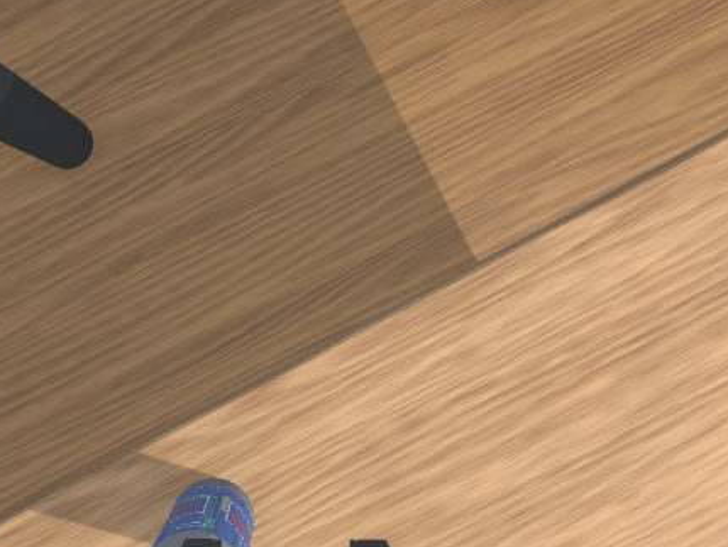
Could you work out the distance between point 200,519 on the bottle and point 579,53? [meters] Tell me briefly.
1.126 meters
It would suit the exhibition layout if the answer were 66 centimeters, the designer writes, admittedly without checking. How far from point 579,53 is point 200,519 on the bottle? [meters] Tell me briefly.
Around 1.126 meters, point to point.
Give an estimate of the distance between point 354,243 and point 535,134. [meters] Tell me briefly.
They're about 0.37 meters apart.
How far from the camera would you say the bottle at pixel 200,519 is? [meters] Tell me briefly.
Estimated at 0.328 meters.
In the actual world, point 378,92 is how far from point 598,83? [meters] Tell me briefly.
It's about 0.387 meters.
